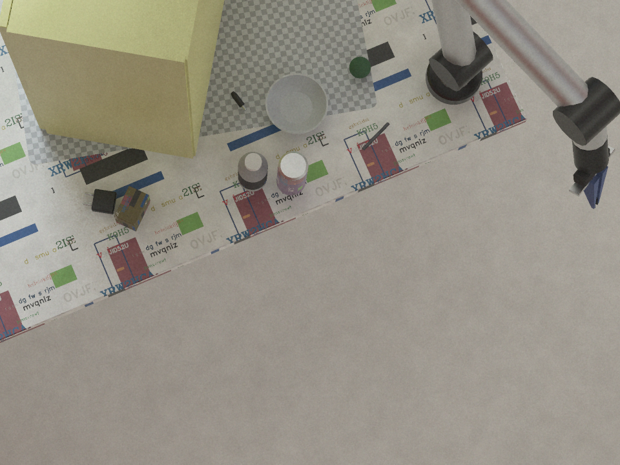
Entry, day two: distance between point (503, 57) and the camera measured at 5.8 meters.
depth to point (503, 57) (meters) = 5.8
